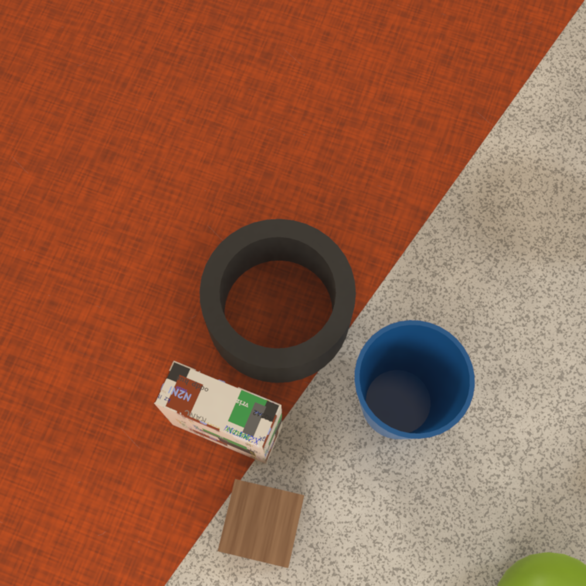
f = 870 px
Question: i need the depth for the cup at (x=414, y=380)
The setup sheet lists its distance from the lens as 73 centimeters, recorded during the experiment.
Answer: 73 centimeters

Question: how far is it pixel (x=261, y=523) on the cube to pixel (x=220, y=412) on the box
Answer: 9.6 centimeters

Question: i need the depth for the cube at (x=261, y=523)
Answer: 64.8 centimeters

